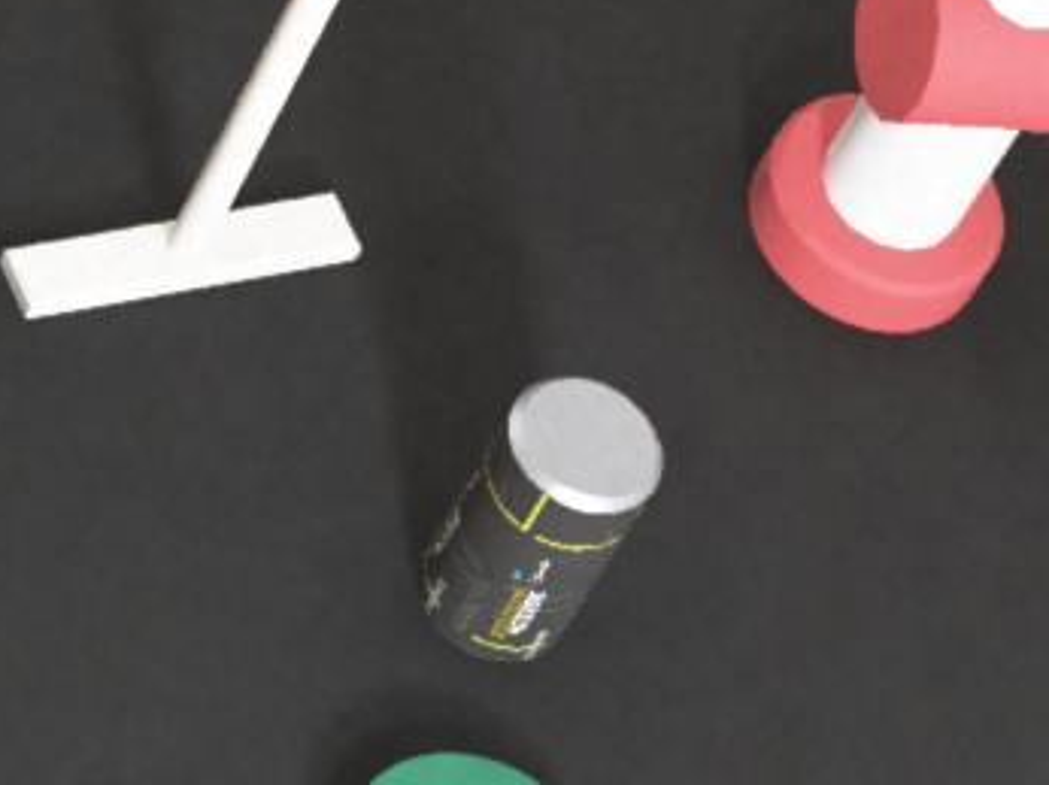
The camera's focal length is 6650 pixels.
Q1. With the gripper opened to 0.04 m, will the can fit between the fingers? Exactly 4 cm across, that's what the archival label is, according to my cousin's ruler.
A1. no

